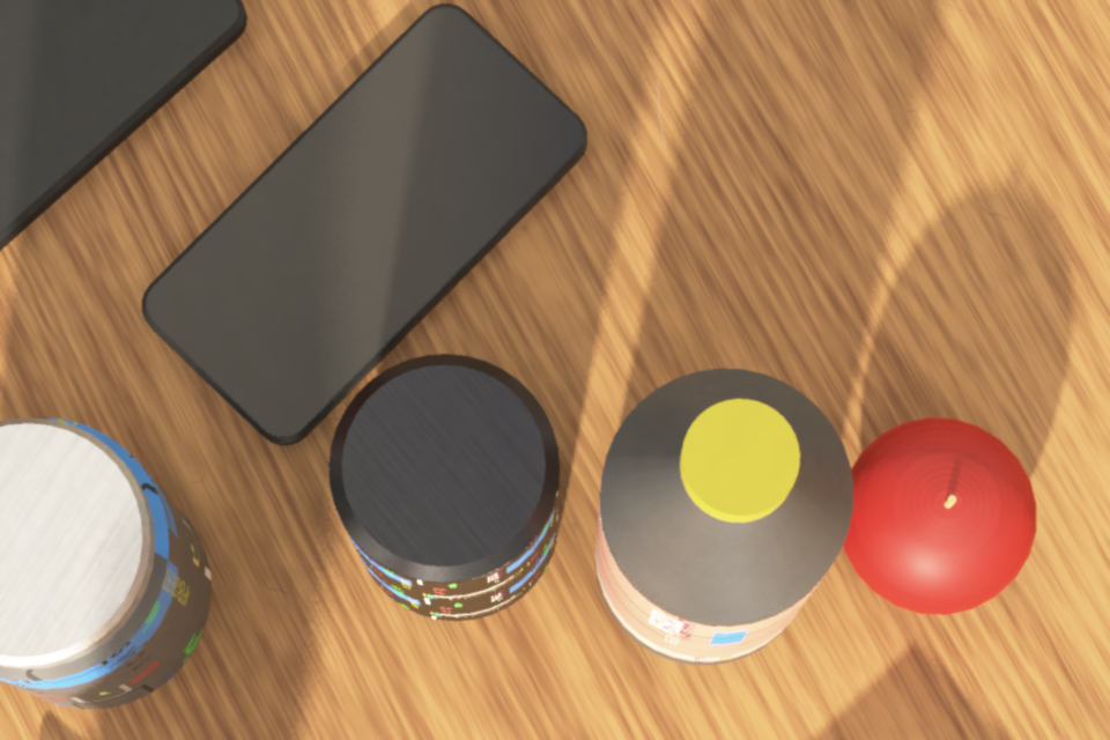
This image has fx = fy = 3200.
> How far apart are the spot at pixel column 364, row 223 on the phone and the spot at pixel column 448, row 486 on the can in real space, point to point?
Roughly 15.6cm.
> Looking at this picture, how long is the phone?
Roughly 14.7cm.
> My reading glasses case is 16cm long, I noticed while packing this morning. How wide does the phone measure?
Roughly 7.1cm.
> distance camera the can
Roughly 90.8cm.
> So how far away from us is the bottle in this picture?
Roughly 81.4cm.
